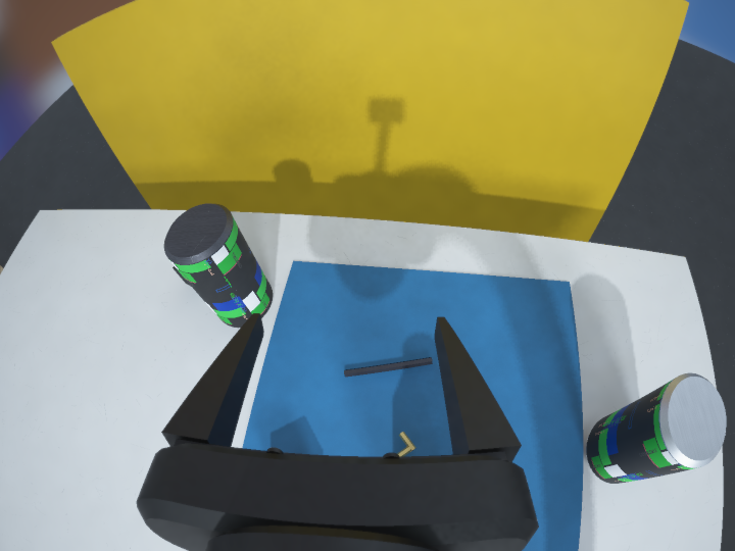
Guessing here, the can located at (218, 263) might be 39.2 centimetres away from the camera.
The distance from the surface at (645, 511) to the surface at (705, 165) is 229 centimetres.
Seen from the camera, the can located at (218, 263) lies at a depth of 28.3 centimetres.
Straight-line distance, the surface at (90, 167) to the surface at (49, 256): 208.3 centimetres.
